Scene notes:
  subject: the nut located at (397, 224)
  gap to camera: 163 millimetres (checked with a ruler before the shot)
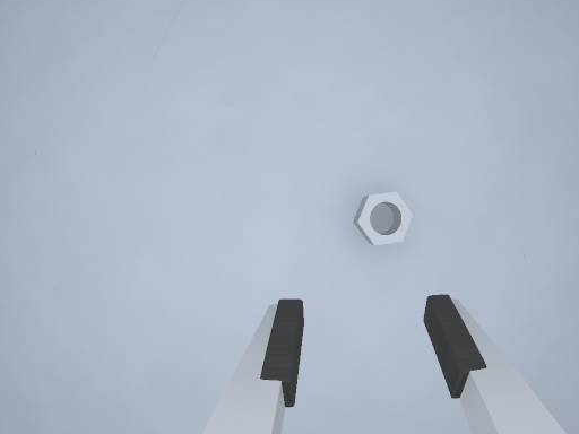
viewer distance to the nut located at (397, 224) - 163 millimetres
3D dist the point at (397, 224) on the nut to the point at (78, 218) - 187 millimetres
